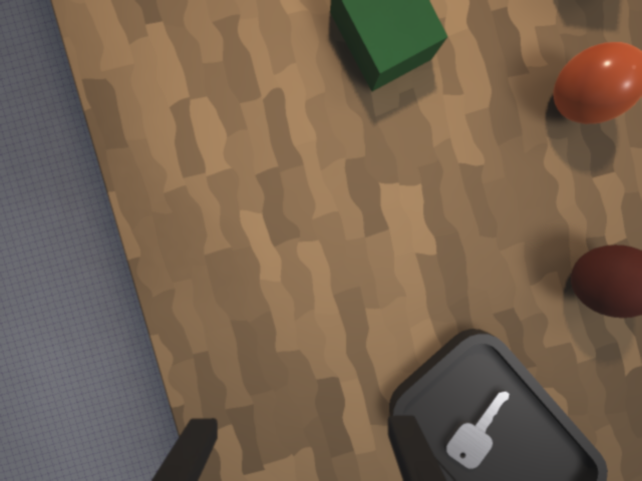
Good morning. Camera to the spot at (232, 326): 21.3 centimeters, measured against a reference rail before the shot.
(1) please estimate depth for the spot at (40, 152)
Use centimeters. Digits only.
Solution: 92.8
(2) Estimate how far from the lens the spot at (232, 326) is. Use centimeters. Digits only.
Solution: 21.3
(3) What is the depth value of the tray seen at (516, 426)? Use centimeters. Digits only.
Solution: 21.8
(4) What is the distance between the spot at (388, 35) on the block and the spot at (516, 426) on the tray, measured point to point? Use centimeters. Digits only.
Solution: 25.1
